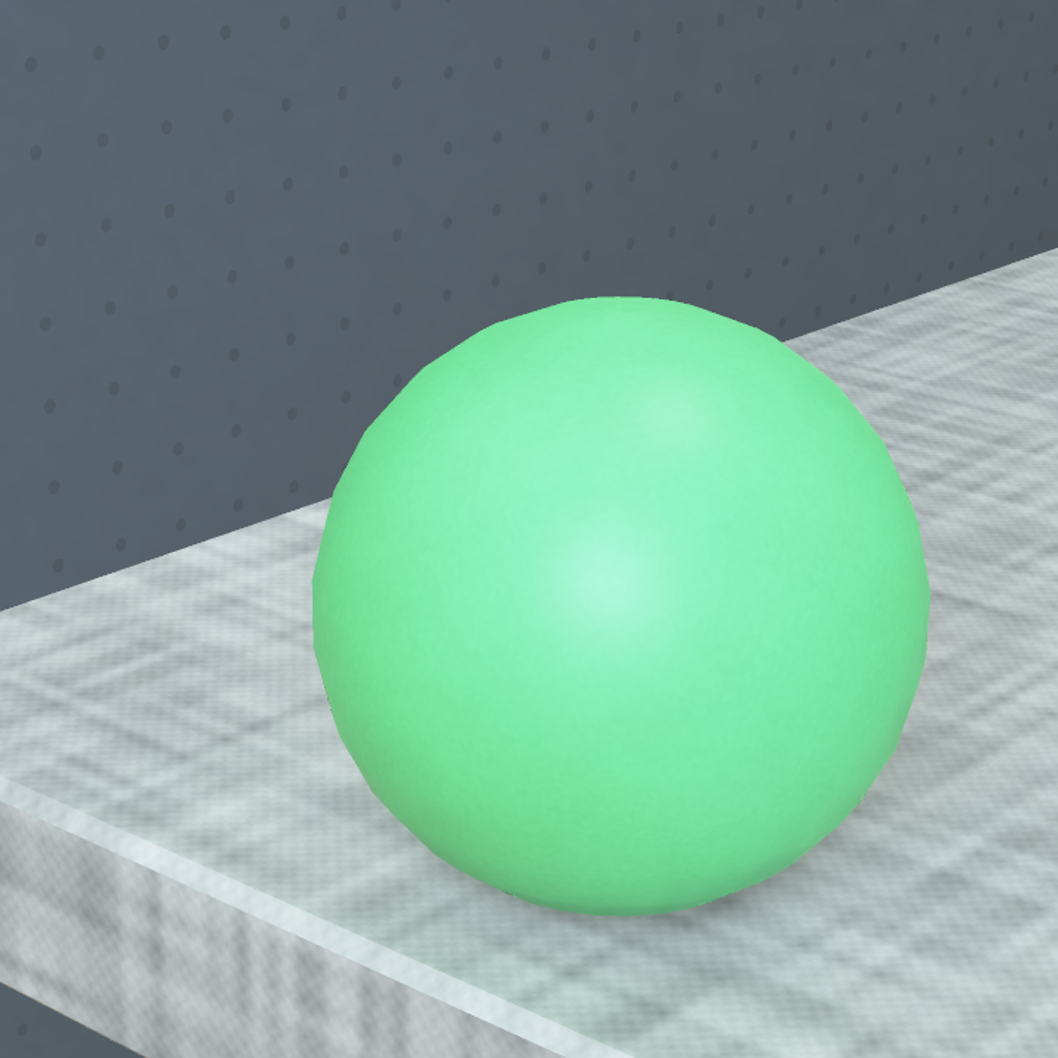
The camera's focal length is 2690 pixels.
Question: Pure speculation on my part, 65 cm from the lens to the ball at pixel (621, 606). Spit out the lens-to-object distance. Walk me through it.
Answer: Physical size: about 6.4 cm
Edges: (329, 703), (912, 509)
Size in the image = sqrt((912 - 329)^2 + (703 - 509)^2) = 614 px
Depth = focal length * physical size / size in the image = 2690 * 6.4 / 614 = 28.0 cm
